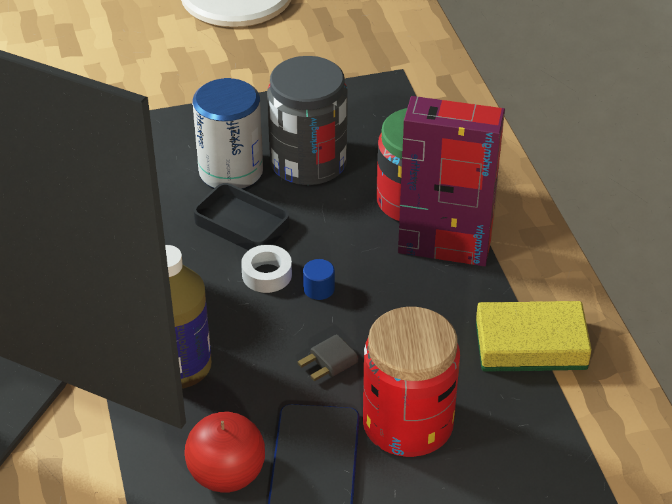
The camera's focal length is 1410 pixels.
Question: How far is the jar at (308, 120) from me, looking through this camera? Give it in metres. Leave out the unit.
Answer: 1.53

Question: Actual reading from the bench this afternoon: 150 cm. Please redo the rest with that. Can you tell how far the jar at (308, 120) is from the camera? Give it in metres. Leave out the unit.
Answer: 1.5

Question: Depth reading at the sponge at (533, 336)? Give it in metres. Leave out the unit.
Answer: 1.37

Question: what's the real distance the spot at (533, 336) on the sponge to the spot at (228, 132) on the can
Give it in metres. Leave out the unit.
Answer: 0.39

